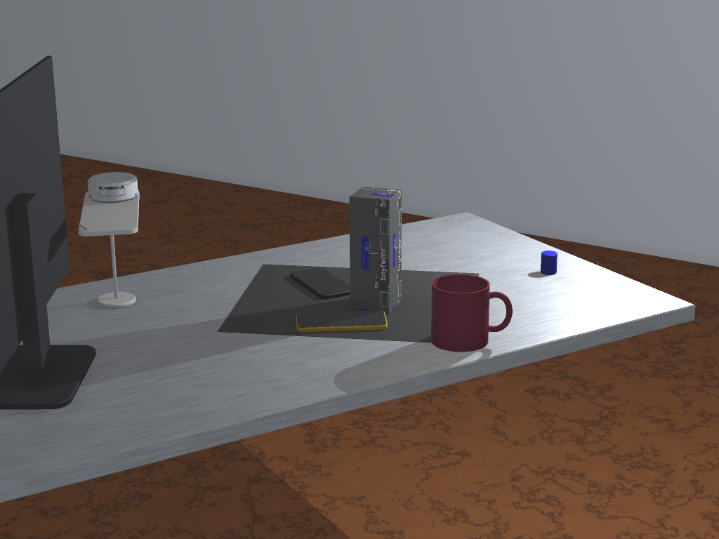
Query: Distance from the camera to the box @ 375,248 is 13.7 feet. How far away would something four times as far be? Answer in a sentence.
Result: That comes to 54.8 feet.
